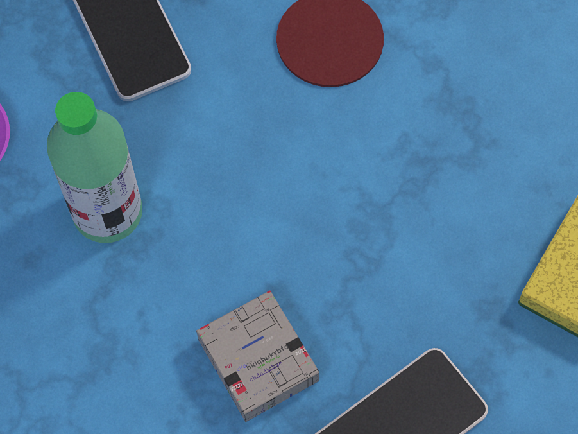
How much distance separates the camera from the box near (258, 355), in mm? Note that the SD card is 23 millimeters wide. 1205 millimeters.
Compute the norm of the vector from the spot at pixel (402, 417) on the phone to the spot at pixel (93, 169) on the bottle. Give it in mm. 323 millimeters.
